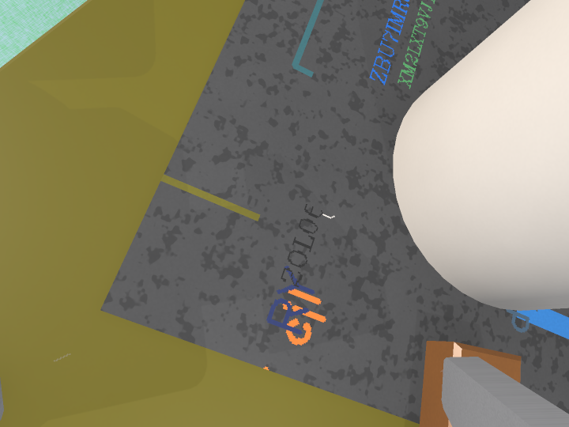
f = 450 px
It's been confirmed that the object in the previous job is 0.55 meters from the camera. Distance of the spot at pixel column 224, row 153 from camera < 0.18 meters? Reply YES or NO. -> YES.
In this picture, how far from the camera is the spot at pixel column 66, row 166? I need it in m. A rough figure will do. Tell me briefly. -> Close to 0.11 meters.
